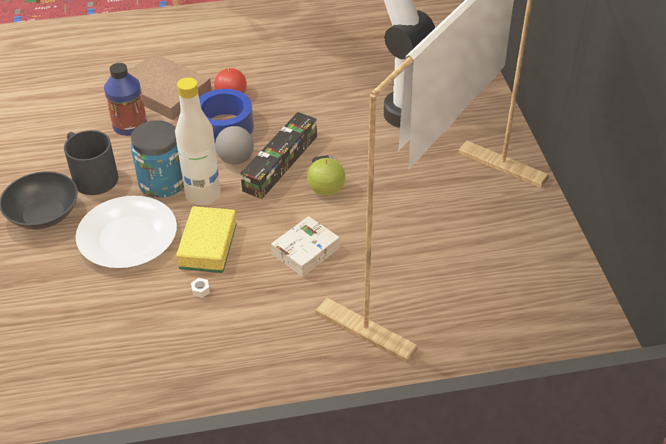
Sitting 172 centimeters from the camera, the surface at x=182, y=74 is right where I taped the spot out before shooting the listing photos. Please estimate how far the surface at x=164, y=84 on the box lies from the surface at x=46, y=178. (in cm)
30
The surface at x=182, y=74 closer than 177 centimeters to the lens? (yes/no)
yes
